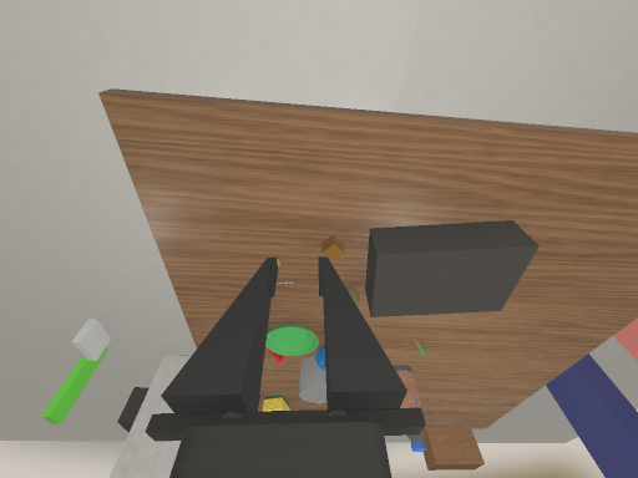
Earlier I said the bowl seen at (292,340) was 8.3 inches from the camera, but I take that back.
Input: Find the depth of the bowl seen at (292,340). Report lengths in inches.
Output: 24.8 inches, roughly.
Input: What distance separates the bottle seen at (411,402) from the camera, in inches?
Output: Around 25.5 inches.
